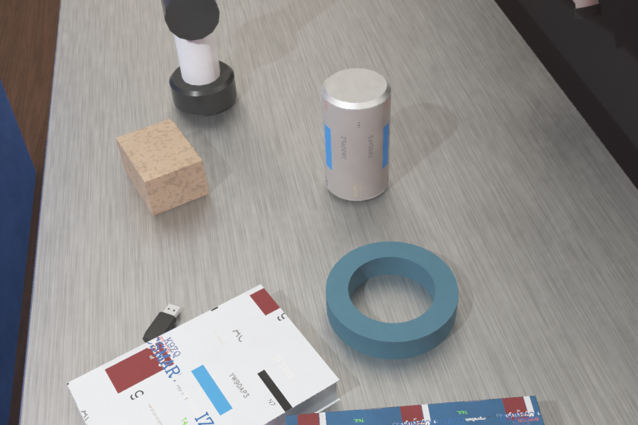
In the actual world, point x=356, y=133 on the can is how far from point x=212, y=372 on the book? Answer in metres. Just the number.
0.261
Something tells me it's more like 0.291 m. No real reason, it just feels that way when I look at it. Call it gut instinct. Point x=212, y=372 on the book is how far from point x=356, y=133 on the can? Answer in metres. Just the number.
0.261
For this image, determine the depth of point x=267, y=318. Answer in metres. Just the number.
0.649
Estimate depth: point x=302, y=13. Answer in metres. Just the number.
1.075
